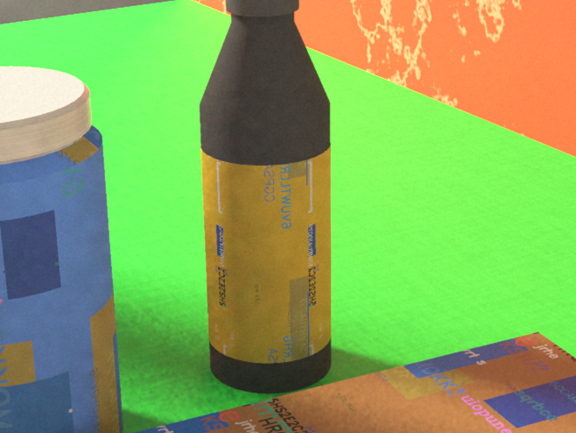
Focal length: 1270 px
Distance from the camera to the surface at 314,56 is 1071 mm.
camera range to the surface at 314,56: 1071 mm
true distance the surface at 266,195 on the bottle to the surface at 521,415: 133 mm
